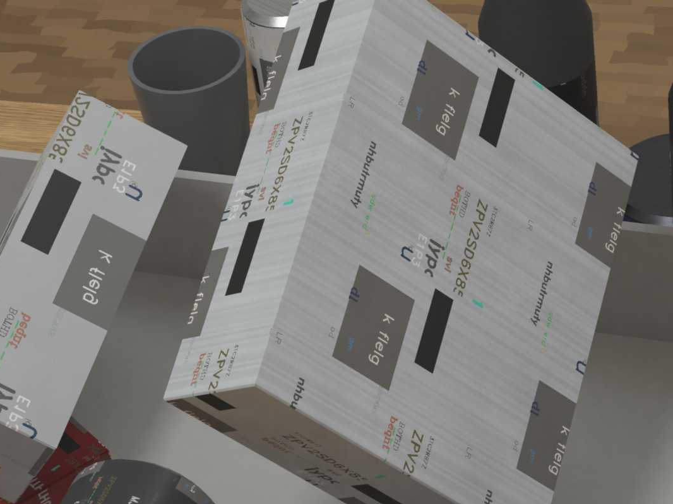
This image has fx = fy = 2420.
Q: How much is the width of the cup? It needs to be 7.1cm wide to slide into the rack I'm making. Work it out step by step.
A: Depth ≈ 134.0 cm
Opposite edges: (139, 105), (247, 98)
Span in the image = √((247 − 139)² + (105 − 98)²) = 108 px
True span = depth × span in the image / focal length = 134.0 × 108 / 2420 = 6.0 cm
